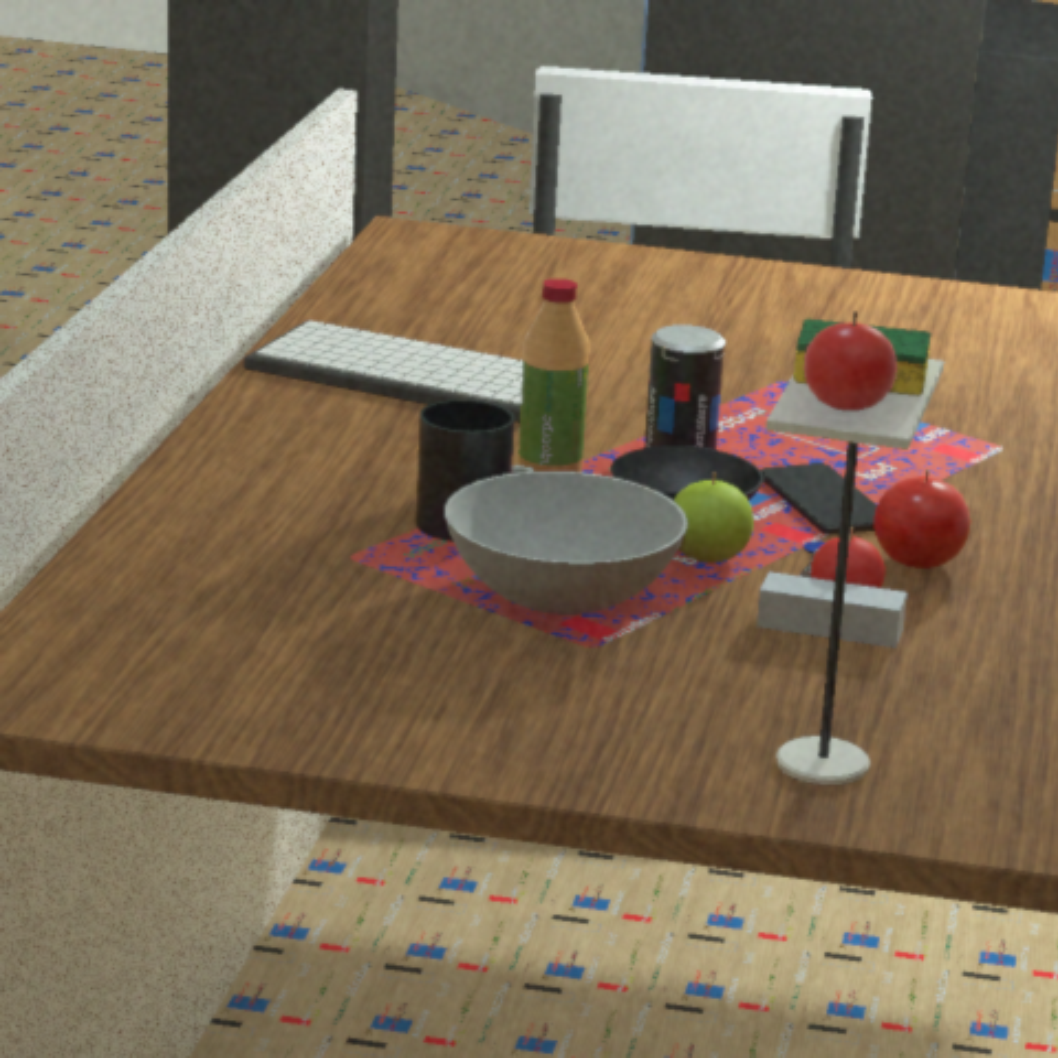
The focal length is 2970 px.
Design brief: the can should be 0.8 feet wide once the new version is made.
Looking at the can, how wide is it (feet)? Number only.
0.2
